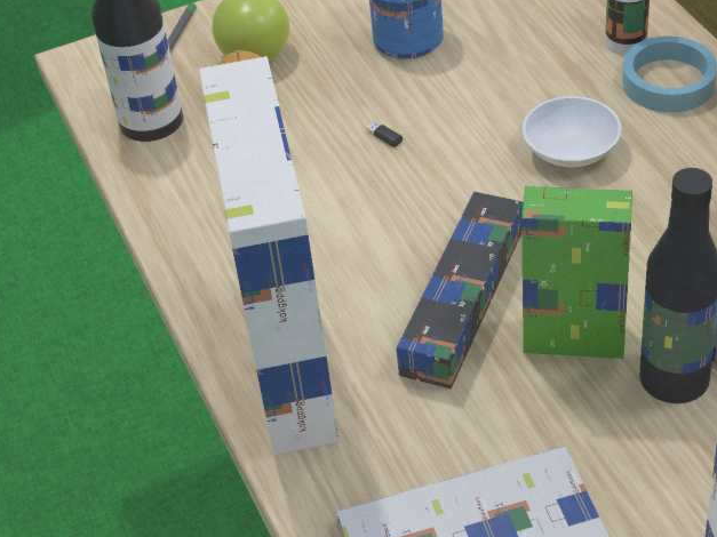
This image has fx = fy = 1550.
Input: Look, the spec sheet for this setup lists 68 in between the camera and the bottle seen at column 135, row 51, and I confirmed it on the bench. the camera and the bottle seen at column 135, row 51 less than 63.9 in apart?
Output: no
